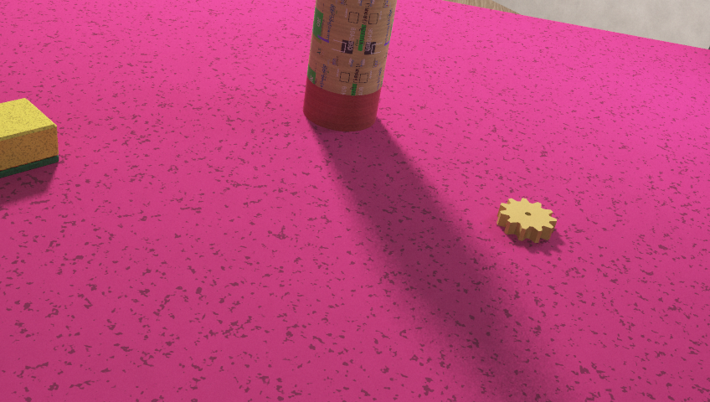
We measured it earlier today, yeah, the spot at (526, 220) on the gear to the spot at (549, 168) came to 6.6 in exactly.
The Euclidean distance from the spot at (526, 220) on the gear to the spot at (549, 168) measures 6.6 in.
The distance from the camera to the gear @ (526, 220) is 35.1 in.
